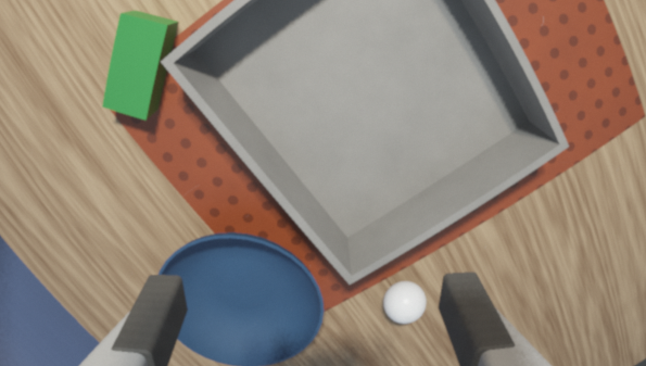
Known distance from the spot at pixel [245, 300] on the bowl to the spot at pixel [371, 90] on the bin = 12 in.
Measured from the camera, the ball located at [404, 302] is 20.8 in away.
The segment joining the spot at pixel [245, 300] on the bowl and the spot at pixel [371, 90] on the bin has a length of 12 in.
